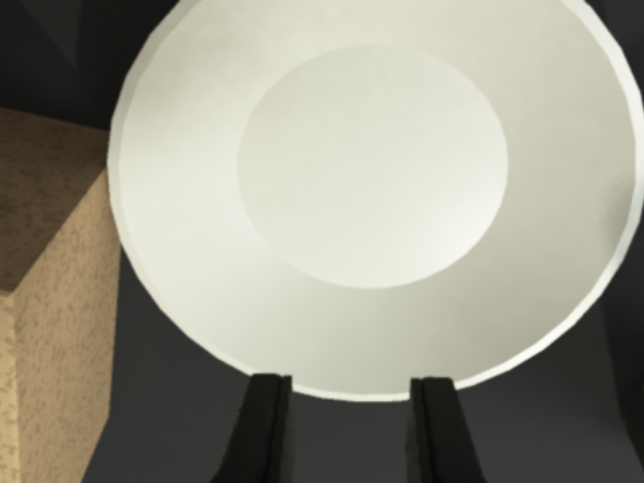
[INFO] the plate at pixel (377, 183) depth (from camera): 19.5 cm
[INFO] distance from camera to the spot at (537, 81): 16.9 cm
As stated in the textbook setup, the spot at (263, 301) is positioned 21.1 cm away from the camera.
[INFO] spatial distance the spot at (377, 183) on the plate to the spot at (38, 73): 10.2 cm
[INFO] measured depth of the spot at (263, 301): 21.1 cm
